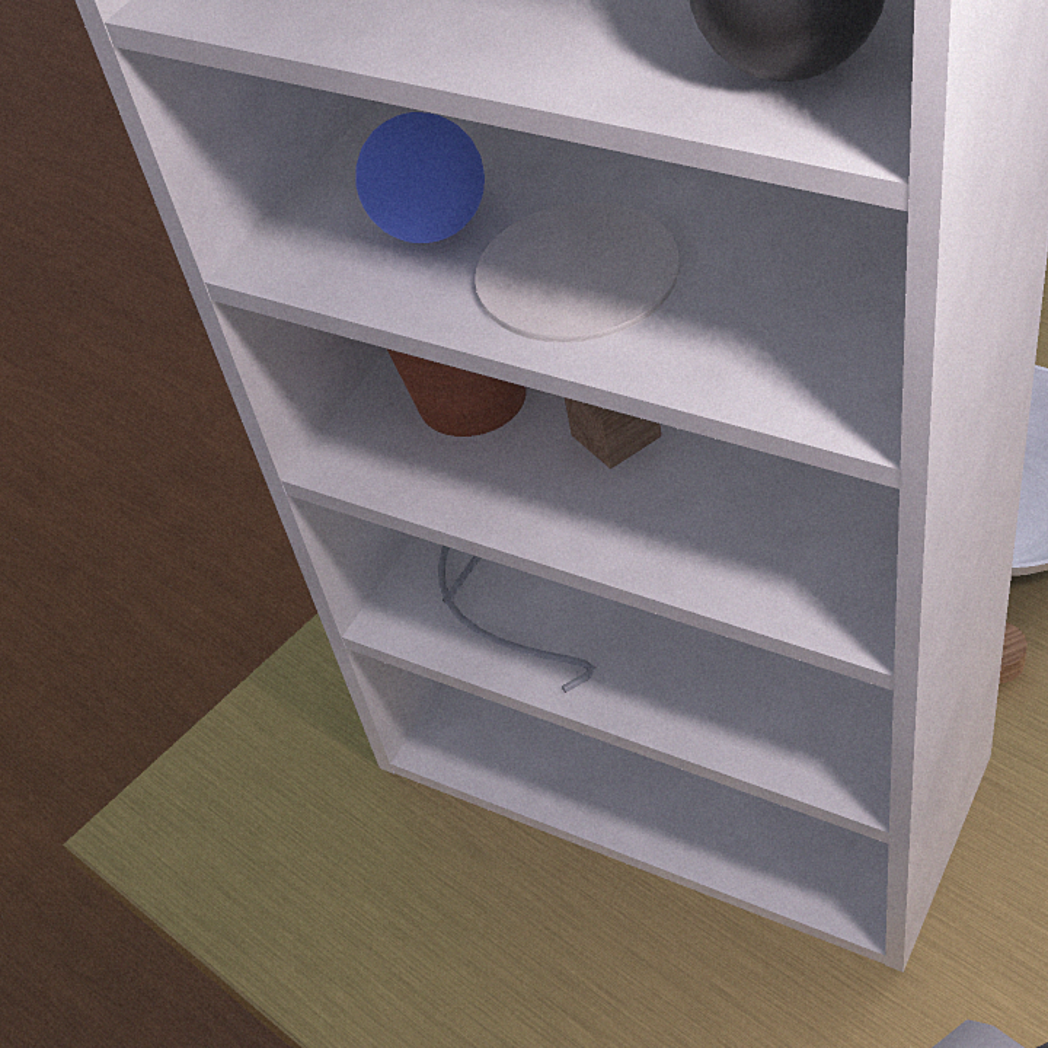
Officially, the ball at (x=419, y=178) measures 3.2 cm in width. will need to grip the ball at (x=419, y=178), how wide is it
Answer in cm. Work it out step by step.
True size = 3.2 cm (as stated)
There's nothing to calculate: the width is 3.2 cm.
